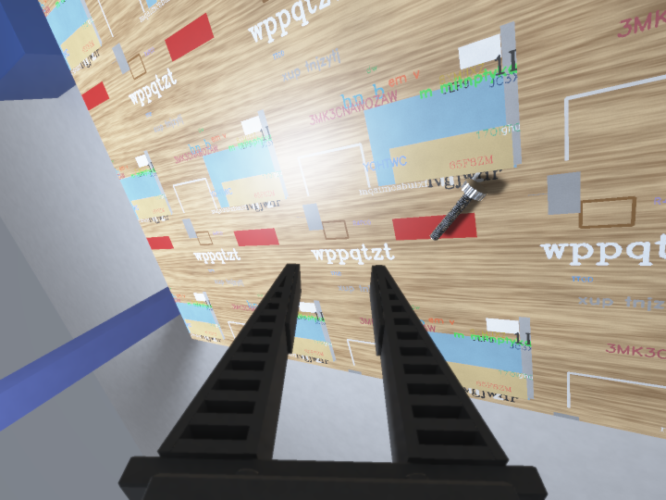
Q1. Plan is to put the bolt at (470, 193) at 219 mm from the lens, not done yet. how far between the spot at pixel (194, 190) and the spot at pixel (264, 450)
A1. roughly 407 mm

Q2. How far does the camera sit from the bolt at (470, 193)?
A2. Somewhere near 244 mm.

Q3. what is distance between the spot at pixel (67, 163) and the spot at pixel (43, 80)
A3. 726 mm

